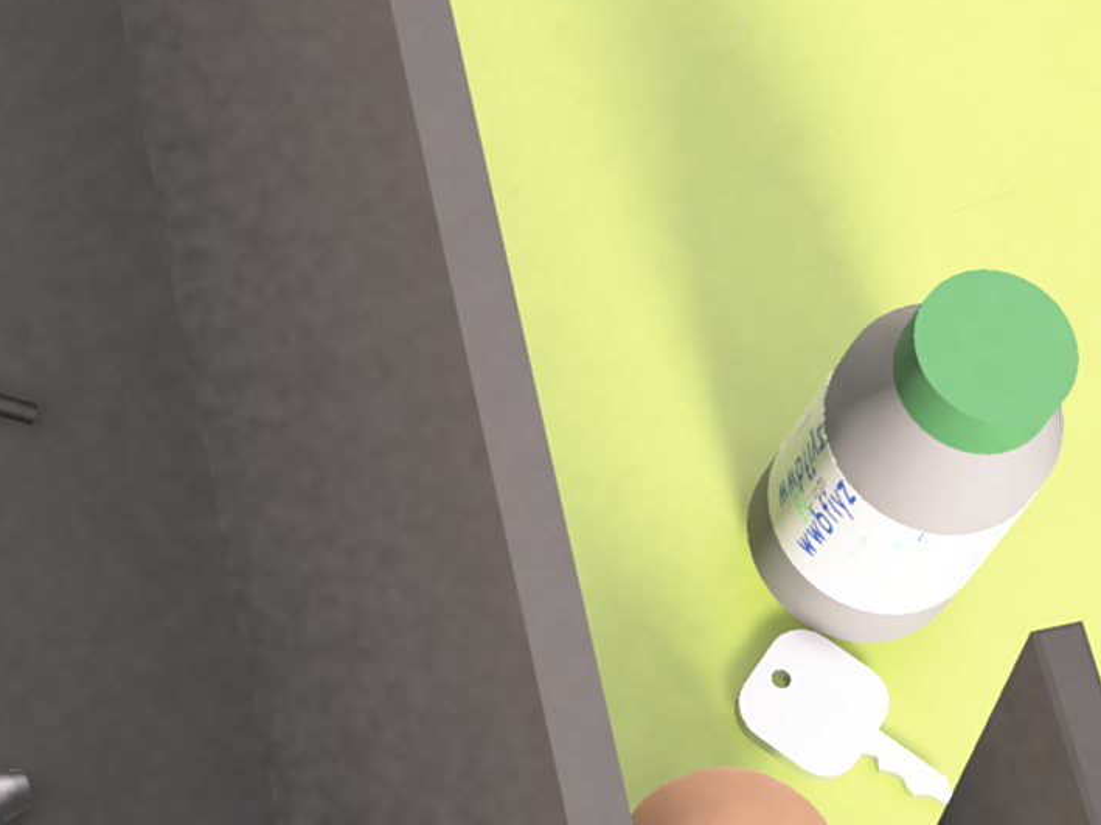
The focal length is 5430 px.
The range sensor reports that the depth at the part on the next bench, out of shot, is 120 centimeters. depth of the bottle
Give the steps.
Actual span ~ 4.1 cm
Edges: (825, 383), (1012, 523)
Span in pixels = sqrt((1012 - 825)**2 + (523 - 383)**2) = 234 px
Depth = focal length * actual span / span in pixels = 5430 * 4.1 / 234 = 95.1 cm
